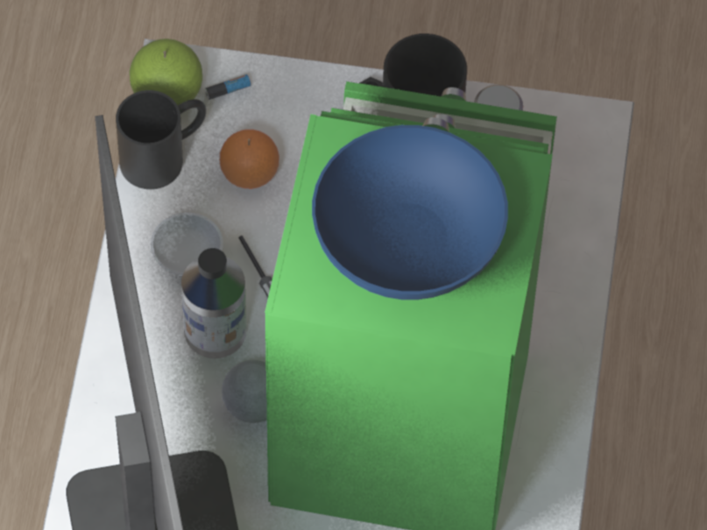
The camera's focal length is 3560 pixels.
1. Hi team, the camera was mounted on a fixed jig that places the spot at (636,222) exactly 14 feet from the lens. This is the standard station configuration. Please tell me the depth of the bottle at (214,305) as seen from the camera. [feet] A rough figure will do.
The depth is 11 feet.
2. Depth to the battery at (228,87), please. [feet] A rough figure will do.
That's 12 feet.
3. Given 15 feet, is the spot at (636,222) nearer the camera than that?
Yep.
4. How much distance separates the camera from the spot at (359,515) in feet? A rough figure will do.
The depth is 11 feet.
